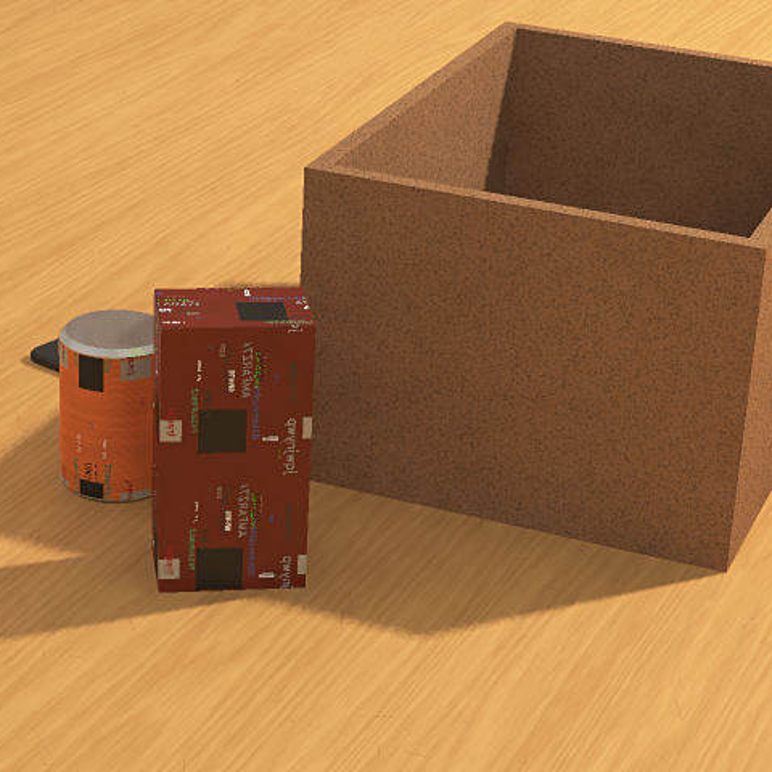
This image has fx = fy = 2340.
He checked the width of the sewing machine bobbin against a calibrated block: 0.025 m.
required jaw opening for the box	0.1 m
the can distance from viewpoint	1.5 m
